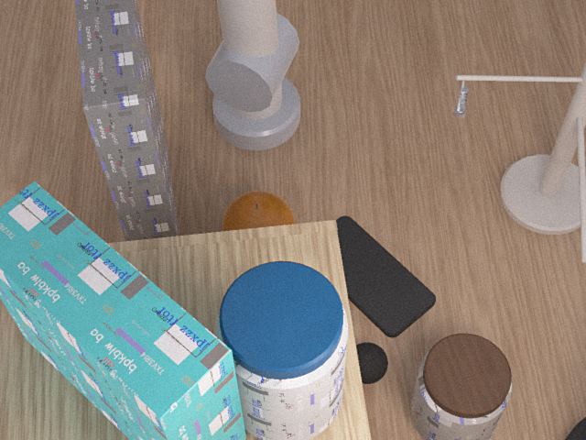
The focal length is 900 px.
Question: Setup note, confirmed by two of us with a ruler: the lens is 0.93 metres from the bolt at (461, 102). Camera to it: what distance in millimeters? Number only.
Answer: 930

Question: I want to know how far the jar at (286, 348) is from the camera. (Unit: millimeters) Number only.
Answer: 613

